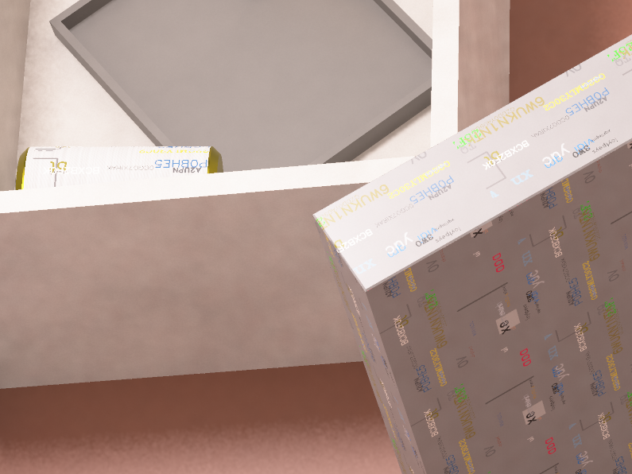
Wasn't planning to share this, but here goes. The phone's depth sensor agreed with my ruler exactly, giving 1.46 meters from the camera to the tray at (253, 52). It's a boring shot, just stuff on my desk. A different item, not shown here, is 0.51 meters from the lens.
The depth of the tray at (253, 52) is 1.46 meters.
